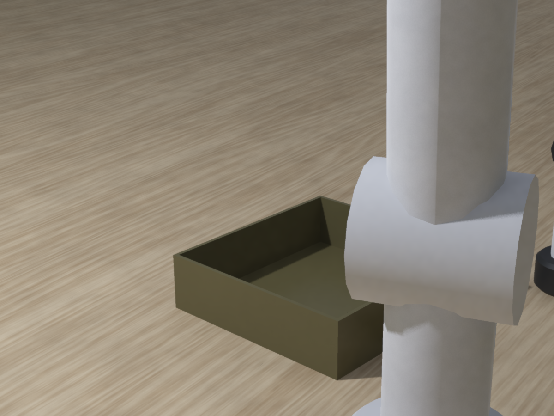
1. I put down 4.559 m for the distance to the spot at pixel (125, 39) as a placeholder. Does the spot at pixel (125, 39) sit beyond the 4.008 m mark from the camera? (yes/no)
No.
